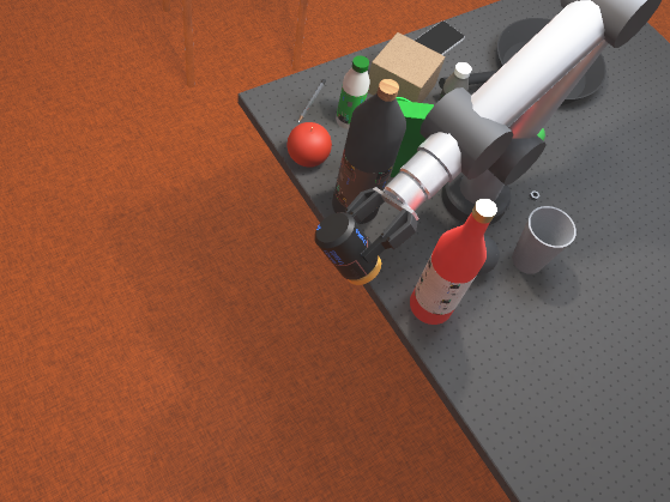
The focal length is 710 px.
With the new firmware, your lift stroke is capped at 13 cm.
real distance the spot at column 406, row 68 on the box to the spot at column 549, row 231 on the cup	42.3 cm
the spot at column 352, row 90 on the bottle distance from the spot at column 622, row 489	81.1 cm
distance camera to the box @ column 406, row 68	140 cm
